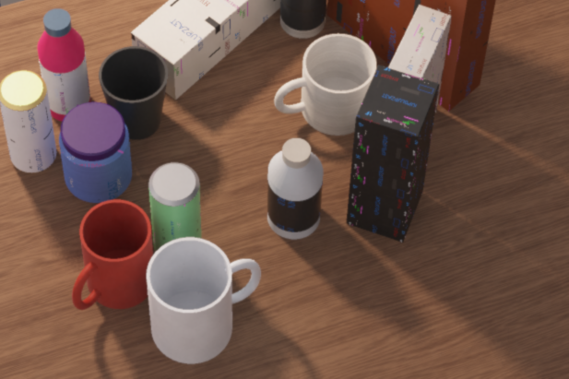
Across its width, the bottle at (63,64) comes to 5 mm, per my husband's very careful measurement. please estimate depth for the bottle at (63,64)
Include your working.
5 mm can't be right, so I'll go by the picture.
Physical span ≈ 5.1 cm
Endpoints: (41, 67), (86, 61)
Span in the image = √((86 - 41)² + (67 - 61)²) = 45 px
Focal length ≈ 1750 px
Depth = focal length · physical span / span in the image = 1750 · 5.1 / 45 = 198.3 cm
